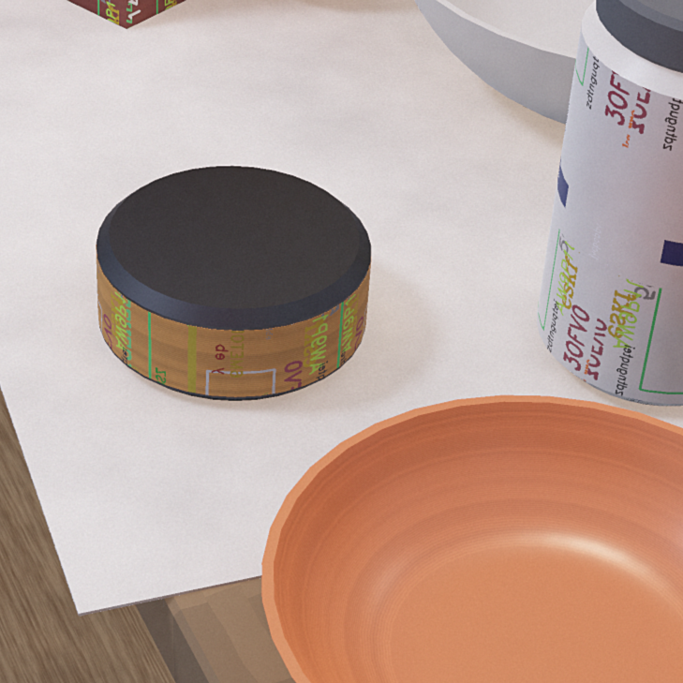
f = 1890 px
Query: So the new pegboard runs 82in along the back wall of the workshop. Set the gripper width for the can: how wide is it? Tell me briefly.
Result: I'd put it at 3.2in.
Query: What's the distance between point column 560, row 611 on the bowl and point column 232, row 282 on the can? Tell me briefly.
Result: I'd say 5.5in.
